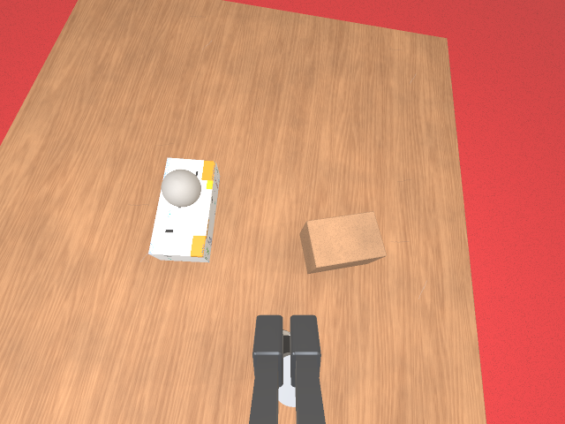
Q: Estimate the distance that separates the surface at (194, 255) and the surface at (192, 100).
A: Roughly 23.8 centimetres.
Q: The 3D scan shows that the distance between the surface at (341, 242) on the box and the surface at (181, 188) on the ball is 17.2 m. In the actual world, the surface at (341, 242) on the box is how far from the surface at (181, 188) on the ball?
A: Roughly 17.2 centimetres. The 17.2 m figure must have the wrong number or unit.
